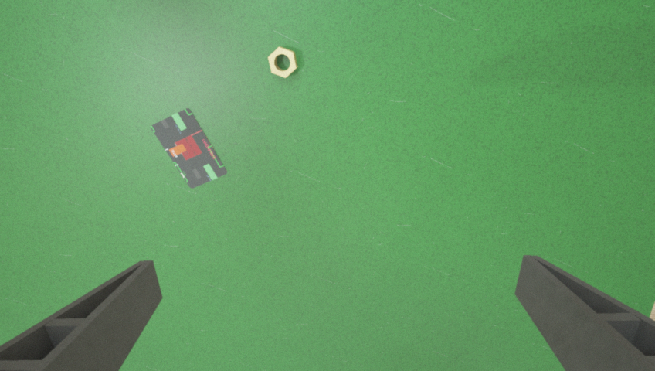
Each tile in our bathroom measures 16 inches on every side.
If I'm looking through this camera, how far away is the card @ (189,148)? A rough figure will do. That's 15 inches.
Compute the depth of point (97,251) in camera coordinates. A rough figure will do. Maybe 18 inches.
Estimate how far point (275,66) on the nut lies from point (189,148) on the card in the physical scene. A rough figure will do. About 6 inches apart.
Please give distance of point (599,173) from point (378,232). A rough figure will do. About 10 inches, straight-line.
